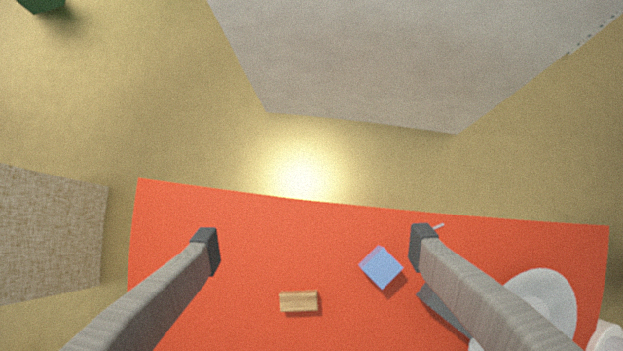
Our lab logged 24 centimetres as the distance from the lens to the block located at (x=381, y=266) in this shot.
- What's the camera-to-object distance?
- The depth is 24 centimetres.
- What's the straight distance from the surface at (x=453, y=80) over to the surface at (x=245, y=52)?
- It comes to 39.3 centimetres.
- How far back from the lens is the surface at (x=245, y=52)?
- It's 53.9 centimetres away.
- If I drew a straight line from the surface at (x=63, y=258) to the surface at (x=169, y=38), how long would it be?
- Straight line: 77.5 centimetres.
